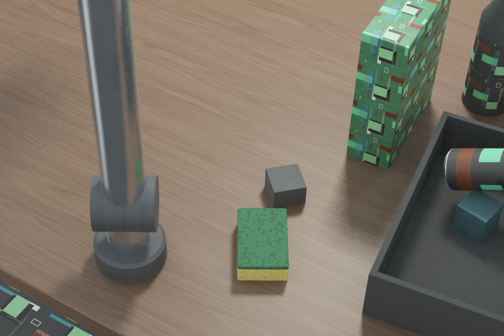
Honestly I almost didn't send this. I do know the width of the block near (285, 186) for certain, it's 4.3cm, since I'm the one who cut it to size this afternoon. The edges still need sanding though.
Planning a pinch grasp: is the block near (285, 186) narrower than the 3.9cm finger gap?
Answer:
nope
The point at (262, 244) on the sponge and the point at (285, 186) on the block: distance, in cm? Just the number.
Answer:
8.3
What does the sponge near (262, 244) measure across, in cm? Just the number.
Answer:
5.1
